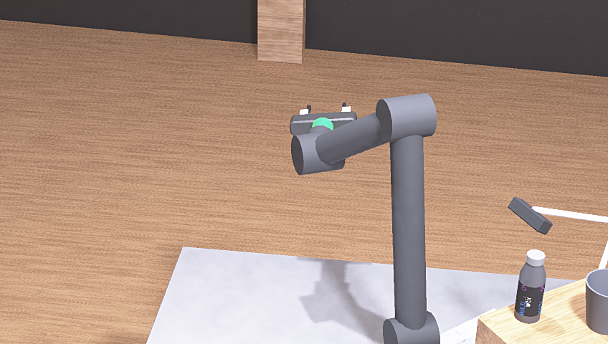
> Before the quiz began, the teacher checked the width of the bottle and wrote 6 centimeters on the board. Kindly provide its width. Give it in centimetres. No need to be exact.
6 centimeters wide.
